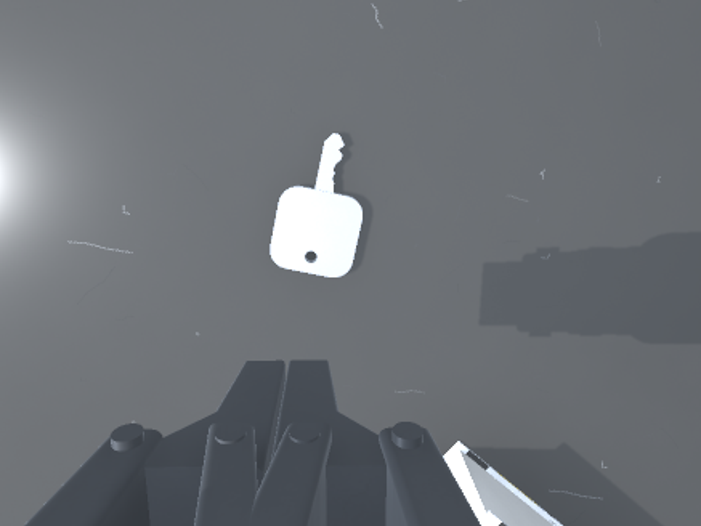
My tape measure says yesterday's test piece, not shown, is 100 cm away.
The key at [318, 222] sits 16 cm from the camera.
